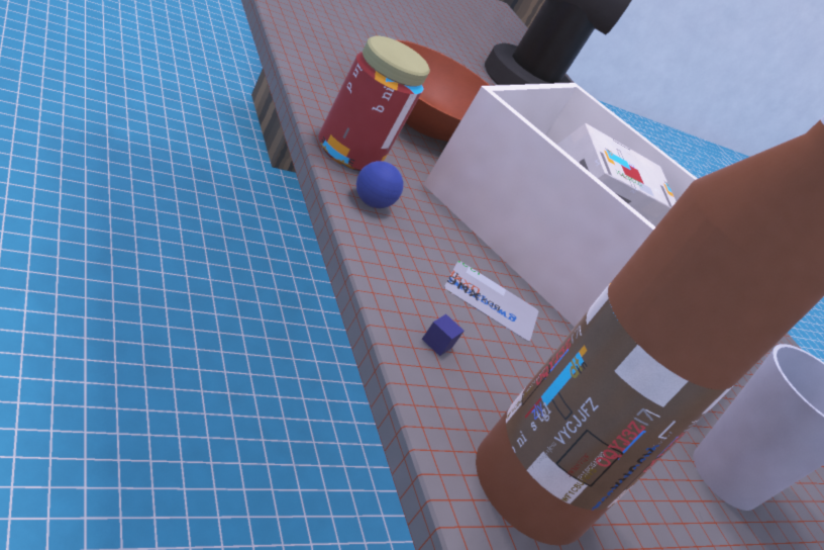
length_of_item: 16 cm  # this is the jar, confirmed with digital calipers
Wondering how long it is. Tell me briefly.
16 cm, as you mentioned.
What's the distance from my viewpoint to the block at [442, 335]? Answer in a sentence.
That's 76.1 cm.
